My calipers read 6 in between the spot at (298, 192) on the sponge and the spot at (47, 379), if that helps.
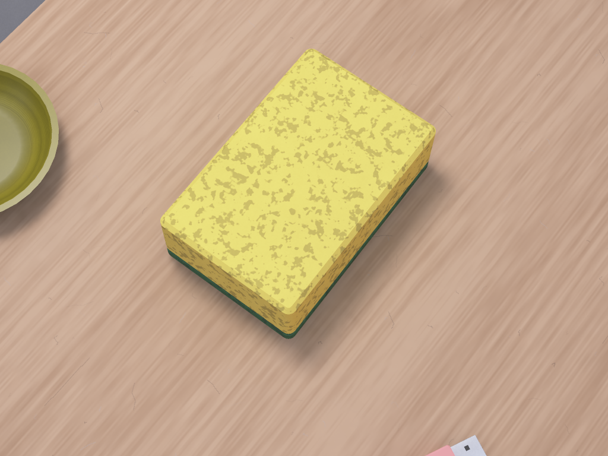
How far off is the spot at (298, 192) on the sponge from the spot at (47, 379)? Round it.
6 in.
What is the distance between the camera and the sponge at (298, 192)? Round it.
About 22 in.
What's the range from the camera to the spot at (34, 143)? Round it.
About 24 in.
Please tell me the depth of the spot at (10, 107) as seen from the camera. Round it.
About 24 in.
